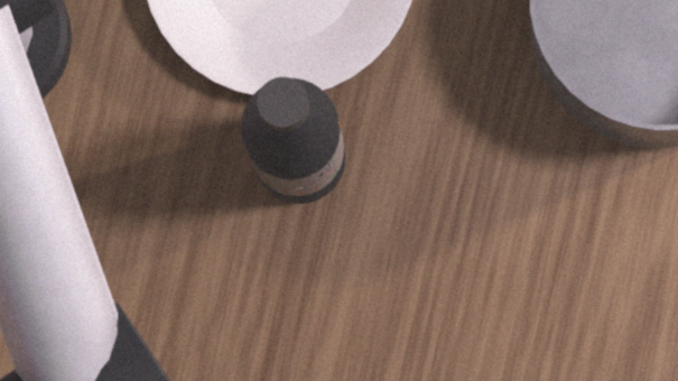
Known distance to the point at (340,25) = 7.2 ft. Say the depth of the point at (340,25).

7.2 ft

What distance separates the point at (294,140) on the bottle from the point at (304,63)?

0.6 ft

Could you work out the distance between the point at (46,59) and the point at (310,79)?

0.5 ft

